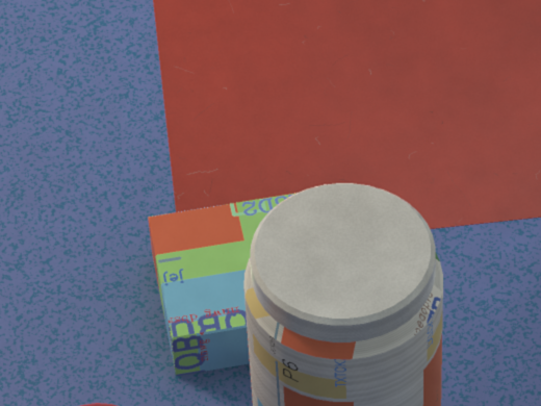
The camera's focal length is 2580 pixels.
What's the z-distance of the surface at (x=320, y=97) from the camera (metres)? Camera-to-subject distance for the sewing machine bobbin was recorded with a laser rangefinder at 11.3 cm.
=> Roughly 1.318 m
